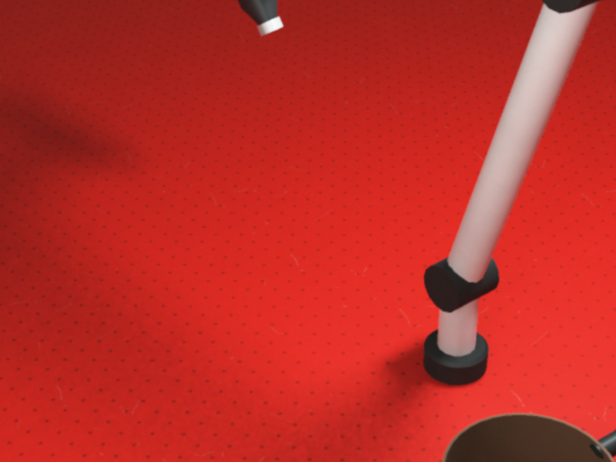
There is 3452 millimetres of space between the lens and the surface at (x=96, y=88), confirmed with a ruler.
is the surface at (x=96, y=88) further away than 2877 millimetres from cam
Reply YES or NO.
YES.
